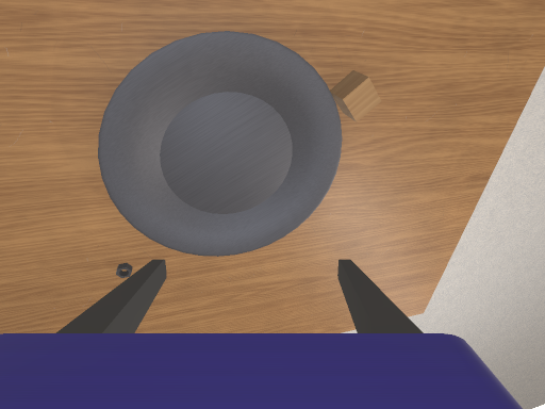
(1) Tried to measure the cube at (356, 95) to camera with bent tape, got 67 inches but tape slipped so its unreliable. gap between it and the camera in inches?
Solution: 12.2 inches
